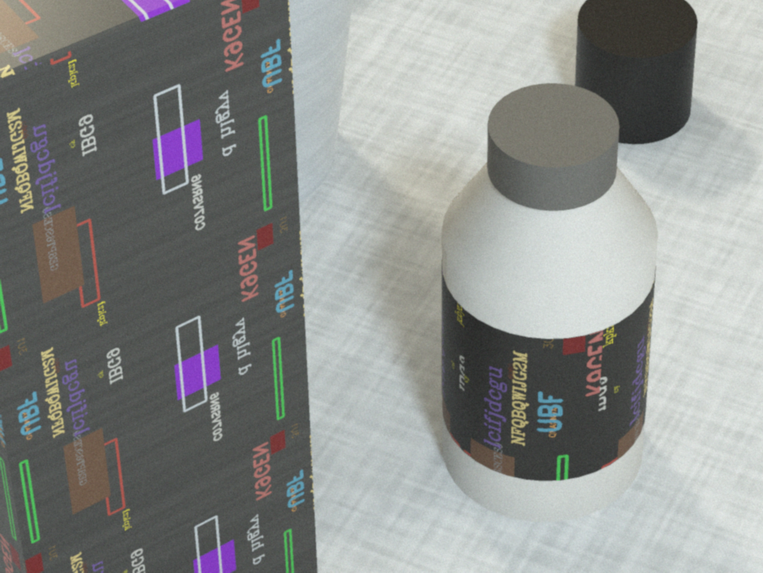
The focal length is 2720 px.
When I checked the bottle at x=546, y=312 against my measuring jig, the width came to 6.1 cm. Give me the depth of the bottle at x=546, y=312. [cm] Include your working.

Actual span = 6.1 cm (given)
Edge pixels: (441, 300), (652, 304)
Span in the image = √((652 − 441)² + (304 − 300)²) = 211 px
Distance = focal length × actual span ÷ span in the image = 2720 × 6.1 ÷ 211 = 78.6 cm
